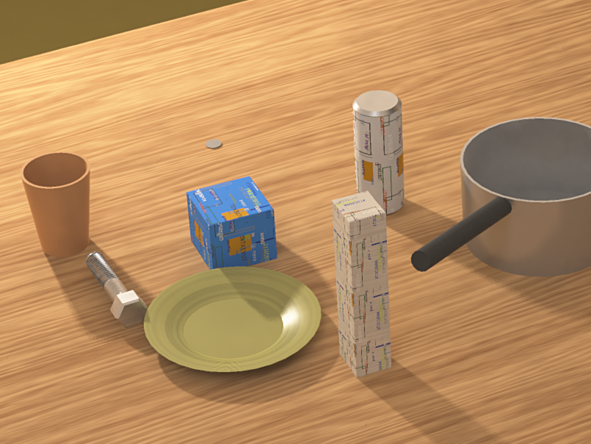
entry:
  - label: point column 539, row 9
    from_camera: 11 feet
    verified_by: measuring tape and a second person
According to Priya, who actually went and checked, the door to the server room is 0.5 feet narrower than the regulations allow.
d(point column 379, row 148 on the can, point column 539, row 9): 2.1 feet
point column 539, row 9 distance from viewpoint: 11 feet
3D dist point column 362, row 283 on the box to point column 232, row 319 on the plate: 0.8 feet
